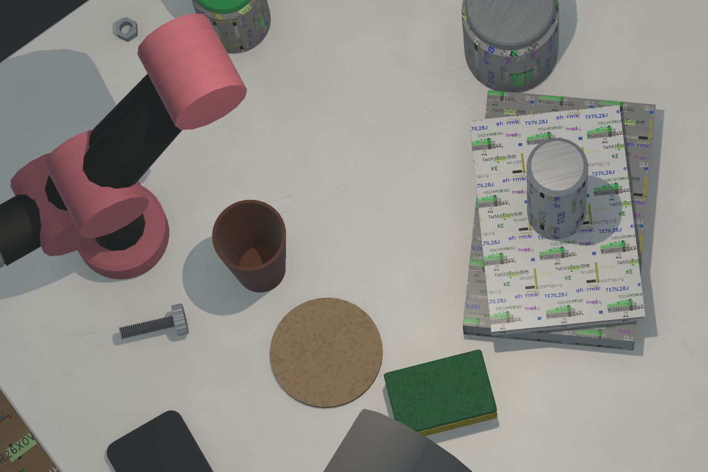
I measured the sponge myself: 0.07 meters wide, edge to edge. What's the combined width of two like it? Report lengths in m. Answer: 0.14 meters
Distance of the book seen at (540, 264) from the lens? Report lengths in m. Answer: about 2.68 meters
